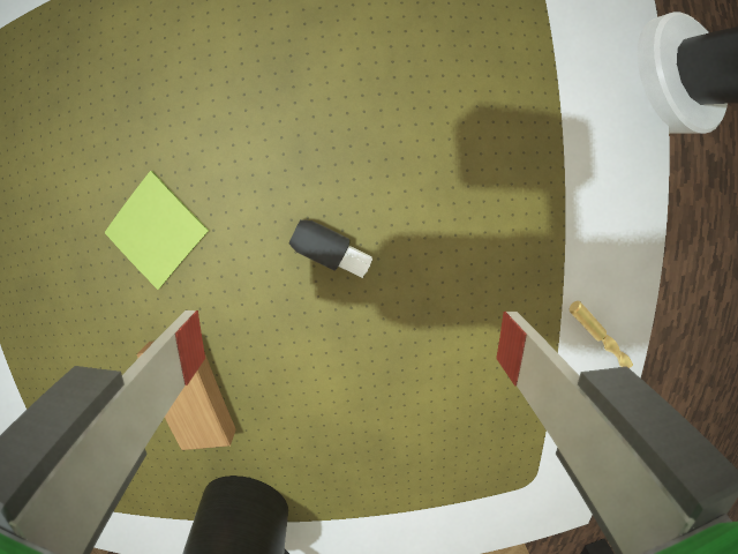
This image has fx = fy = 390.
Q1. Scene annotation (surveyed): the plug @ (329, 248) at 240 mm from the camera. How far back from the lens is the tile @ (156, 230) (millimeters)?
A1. Along the camera's viewing axis, the tile @ (156, 230) is 241 mm out.

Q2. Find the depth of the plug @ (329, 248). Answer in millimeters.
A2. The range from the camera to the plug @ (329, 248) is 240 mm.

